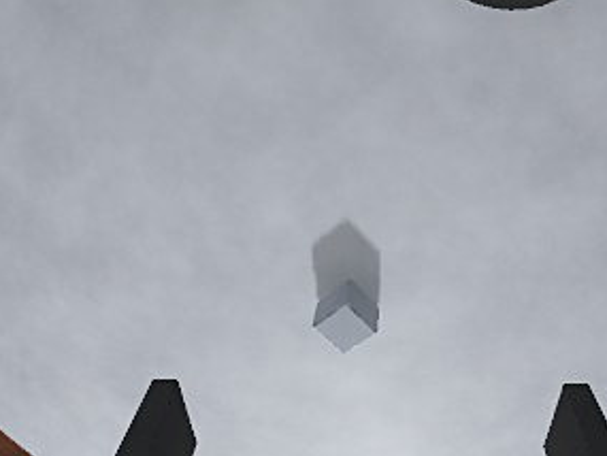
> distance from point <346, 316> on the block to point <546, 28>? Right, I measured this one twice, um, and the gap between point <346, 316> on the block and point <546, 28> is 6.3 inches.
I get 6.3 inches.
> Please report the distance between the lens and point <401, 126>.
9.1 inches from the camera.
